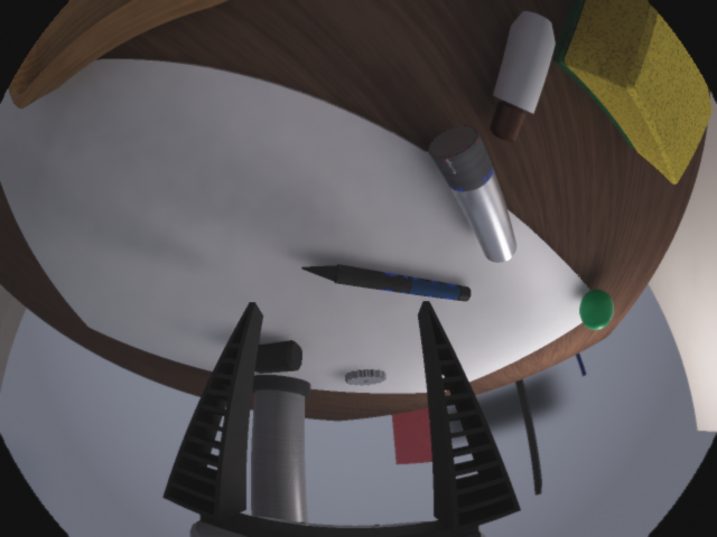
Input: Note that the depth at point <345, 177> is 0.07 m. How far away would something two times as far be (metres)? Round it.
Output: 0.14
